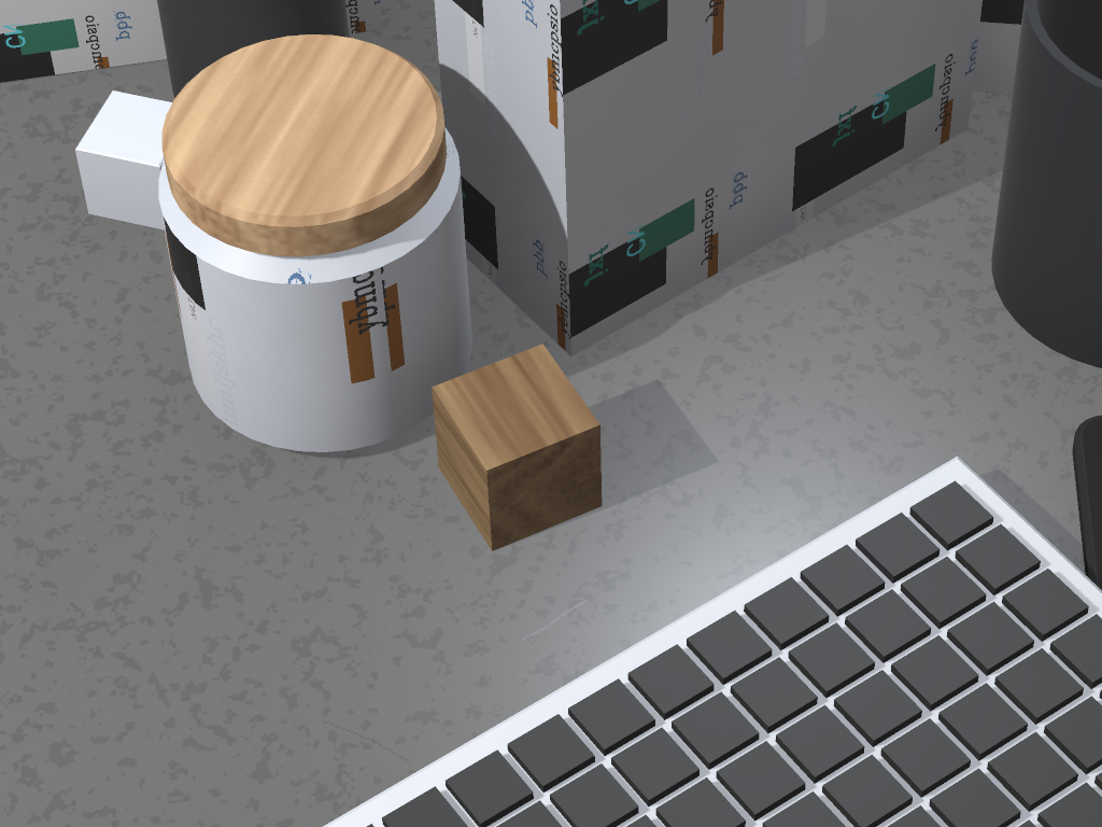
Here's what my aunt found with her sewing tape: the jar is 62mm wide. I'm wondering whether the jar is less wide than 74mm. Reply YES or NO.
YES.

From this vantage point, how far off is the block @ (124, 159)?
Around 642mm.

